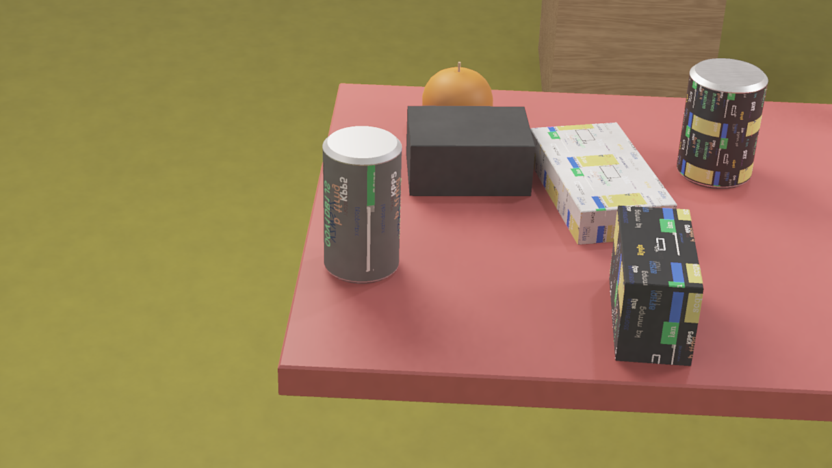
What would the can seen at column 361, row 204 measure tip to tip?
Around 13.4 centimeters
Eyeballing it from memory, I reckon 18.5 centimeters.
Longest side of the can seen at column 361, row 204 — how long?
Around 13.4 centimeters
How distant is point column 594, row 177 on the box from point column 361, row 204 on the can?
Around 25.9 centimeters
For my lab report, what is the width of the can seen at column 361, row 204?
Around 6.4 centimeters
